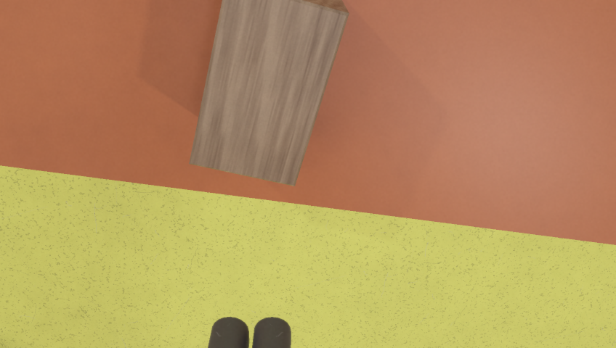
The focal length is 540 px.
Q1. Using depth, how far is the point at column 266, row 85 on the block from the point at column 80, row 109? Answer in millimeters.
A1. Roughly 122 millimetres

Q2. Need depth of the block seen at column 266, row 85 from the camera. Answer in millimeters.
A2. Roughly 245 millimetres

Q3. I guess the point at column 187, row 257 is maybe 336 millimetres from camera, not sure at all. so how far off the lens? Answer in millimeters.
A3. Roughly 357 millimetres

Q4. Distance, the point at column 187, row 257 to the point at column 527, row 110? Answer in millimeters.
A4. Roughly 230 millimetres

